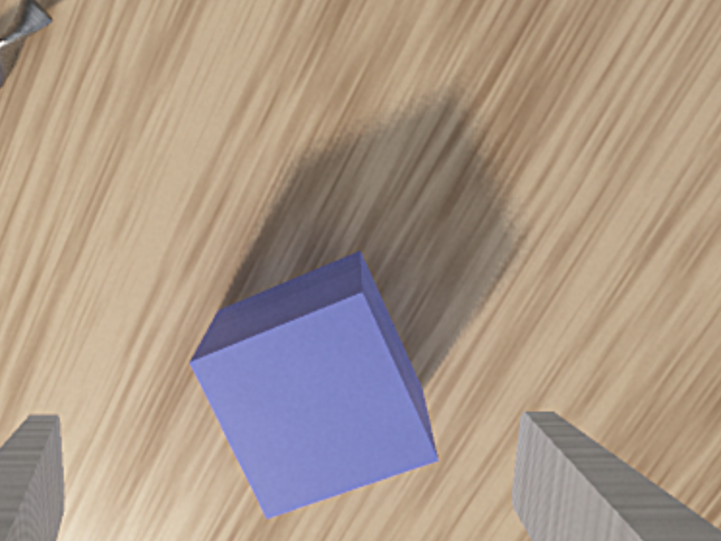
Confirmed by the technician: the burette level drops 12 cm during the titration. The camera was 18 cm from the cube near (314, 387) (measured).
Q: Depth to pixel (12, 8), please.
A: The camera is 19.8 cm from pixel (12, 8).
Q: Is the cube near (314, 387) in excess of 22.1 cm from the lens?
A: no
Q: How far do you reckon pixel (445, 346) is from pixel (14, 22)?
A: 13.6 cm
